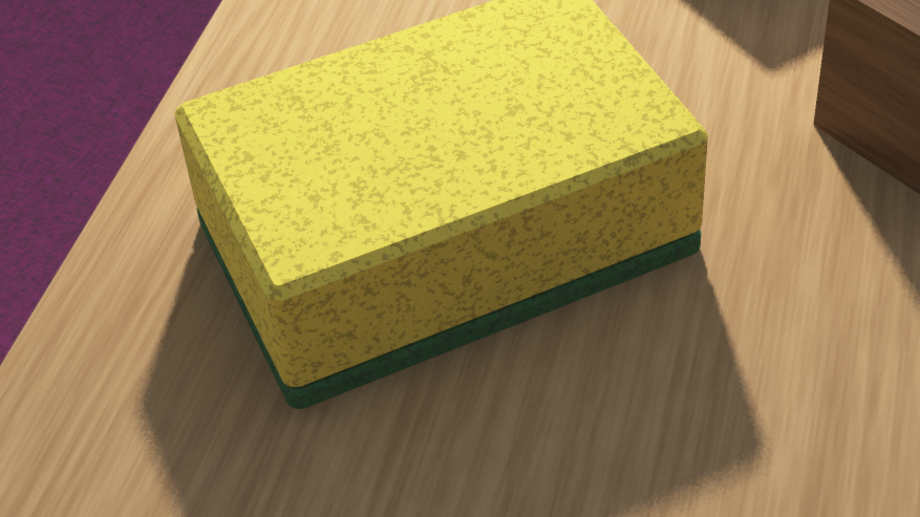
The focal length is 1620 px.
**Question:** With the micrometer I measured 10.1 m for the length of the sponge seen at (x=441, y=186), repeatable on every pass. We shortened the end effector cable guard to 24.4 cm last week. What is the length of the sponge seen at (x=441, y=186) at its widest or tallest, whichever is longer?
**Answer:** 10.1 m can't be right. It looks like about 10.1 cm.

